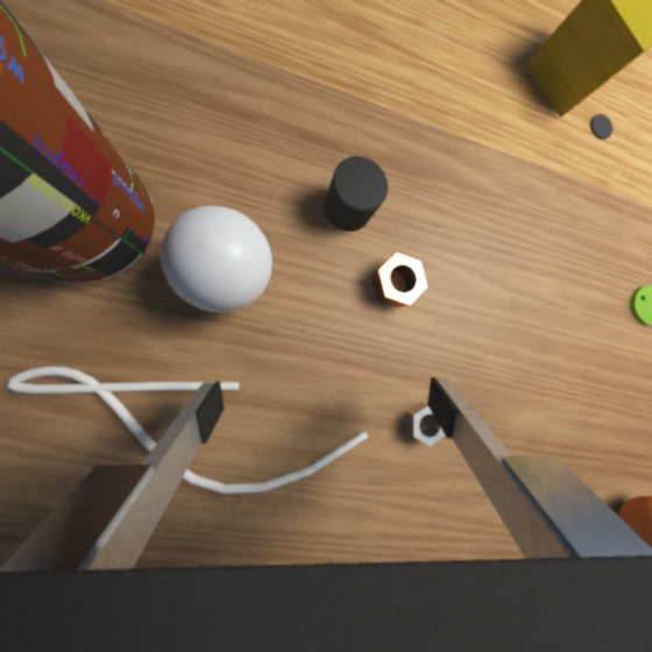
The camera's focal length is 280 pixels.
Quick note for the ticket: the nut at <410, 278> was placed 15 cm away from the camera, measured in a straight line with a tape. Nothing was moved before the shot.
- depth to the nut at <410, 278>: 15 cm
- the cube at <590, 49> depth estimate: 16 cm
